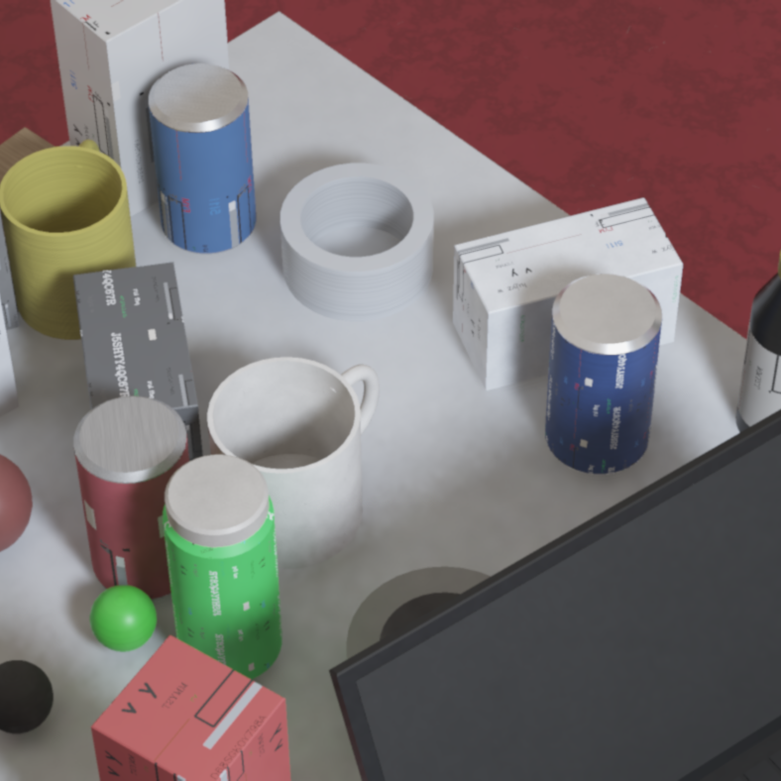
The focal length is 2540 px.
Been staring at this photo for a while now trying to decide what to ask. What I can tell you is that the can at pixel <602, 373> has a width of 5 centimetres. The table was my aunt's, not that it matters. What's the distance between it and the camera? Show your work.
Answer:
Actual size = 5.0 cm, as given
Edge pixels: (549, 370), (655, 378)
Size in the image = √((655 − 549)² + (378 − 370)²) = 106 px
Depth = focal length × actual size ÷ size in the image = 2540 × 5.0 ÷ 106 = 119.8 cm
